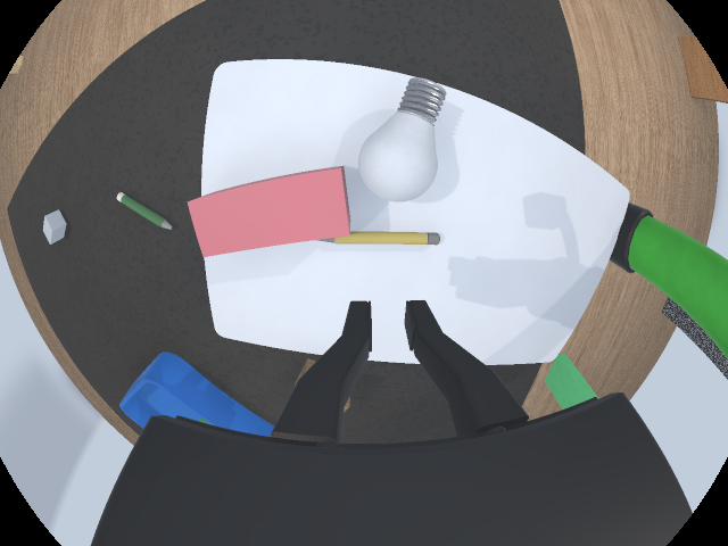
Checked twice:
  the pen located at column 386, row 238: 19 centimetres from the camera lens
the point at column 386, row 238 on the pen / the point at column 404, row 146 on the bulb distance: 8 centimetres.
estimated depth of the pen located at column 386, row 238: 19 centimetres.
